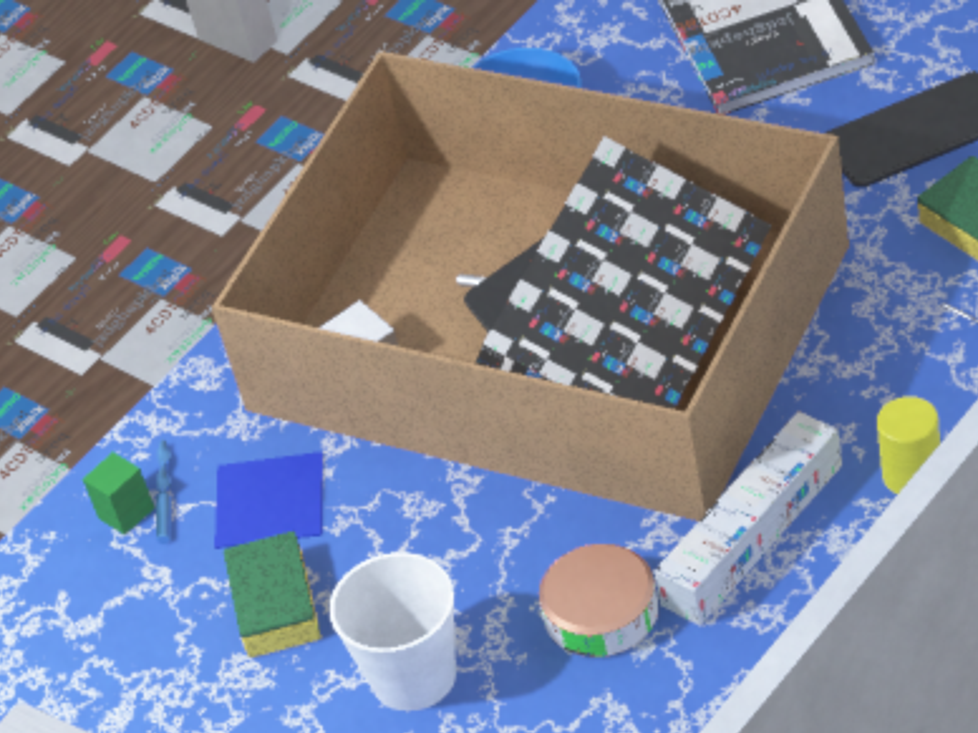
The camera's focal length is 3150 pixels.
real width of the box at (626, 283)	15 cm.
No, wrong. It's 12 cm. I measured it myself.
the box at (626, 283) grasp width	12 cm.
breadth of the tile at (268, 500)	7 cm.
